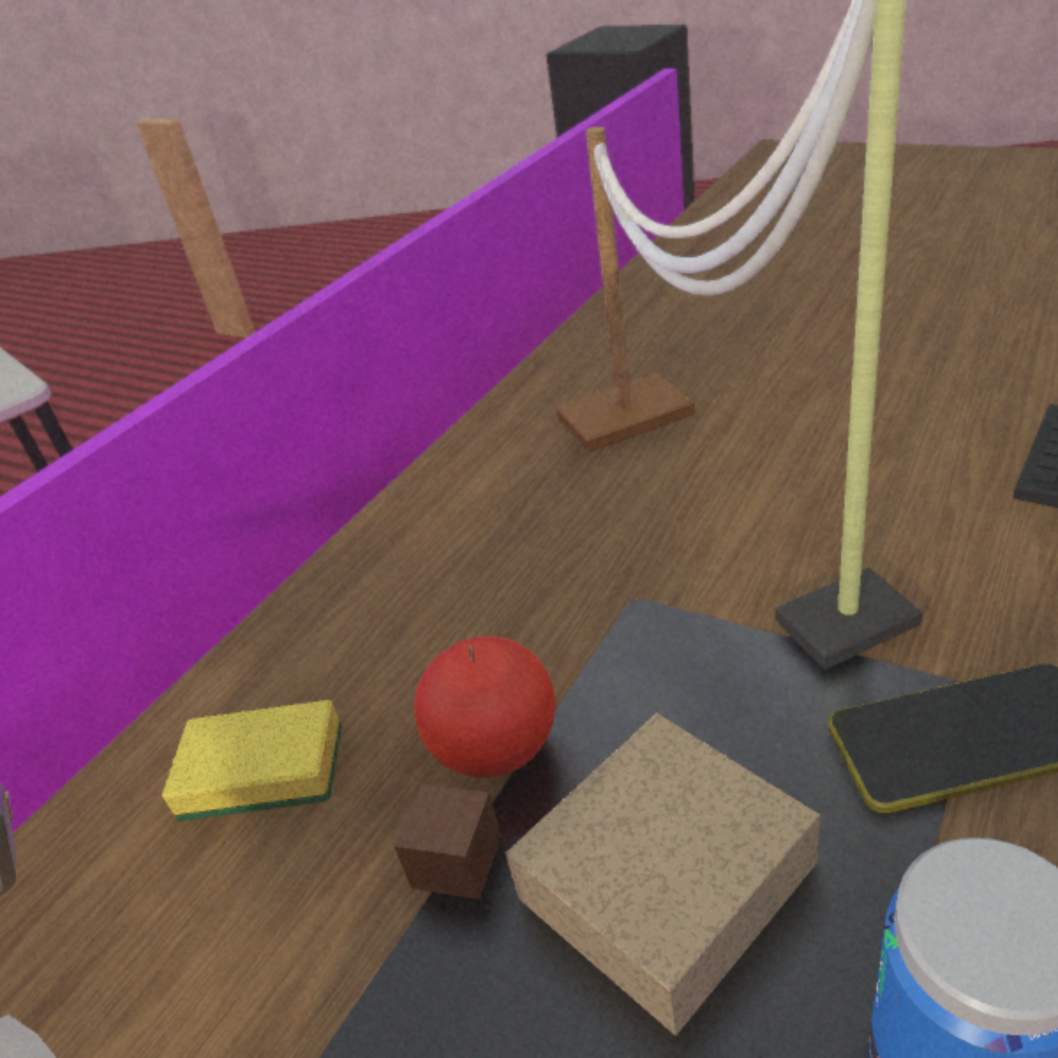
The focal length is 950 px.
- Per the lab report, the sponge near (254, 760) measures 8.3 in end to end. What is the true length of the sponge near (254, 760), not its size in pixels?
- 8.3 in
